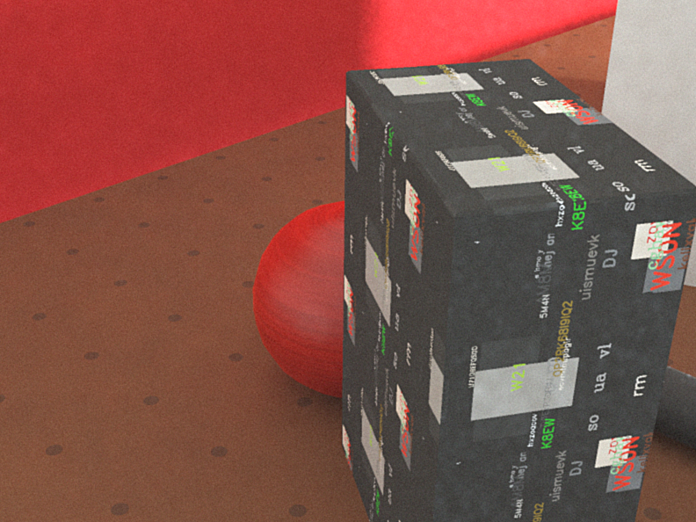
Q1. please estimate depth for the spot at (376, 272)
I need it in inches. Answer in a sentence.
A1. It's about 11.4 inches away.

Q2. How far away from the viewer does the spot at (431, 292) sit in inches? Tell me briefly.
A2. About 9.4 inches from the camera.

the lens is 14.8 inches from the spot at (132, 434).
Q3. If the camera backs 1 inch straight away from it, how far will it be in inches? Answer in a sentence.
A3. That would be 15.8 inches.

